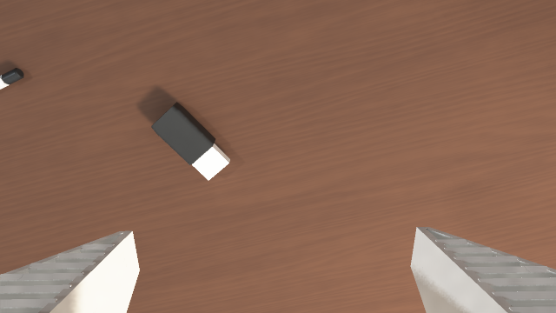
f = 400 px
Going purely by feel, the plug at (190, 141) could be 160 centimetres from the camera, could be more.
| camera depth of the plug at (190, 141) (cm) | 29 |
